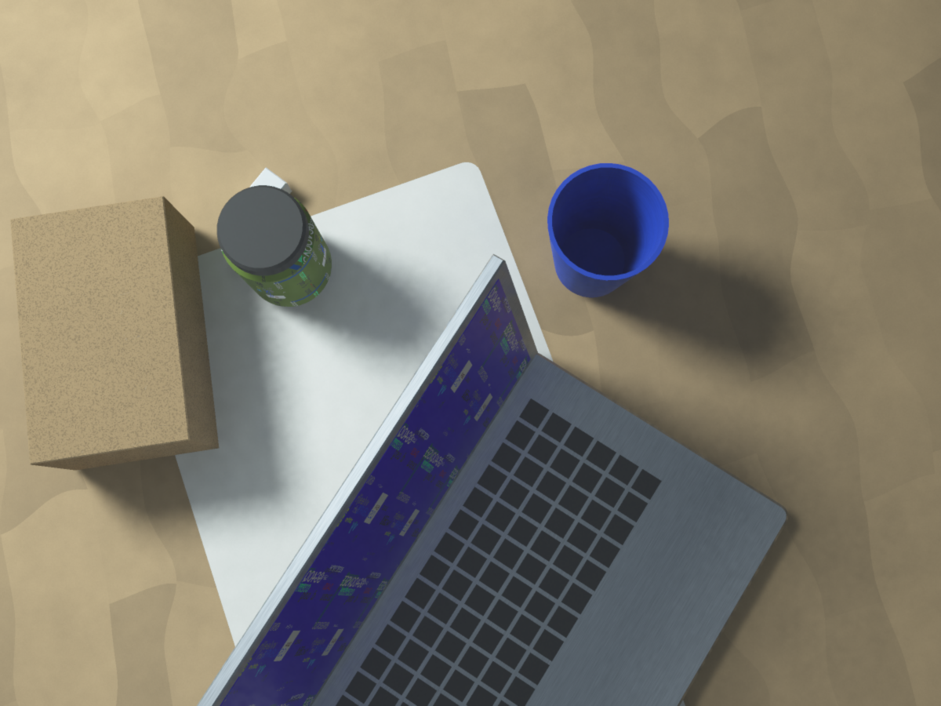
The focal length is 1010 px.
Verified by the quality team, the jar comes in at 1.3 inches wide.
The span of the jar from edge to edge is 1.3 inches.
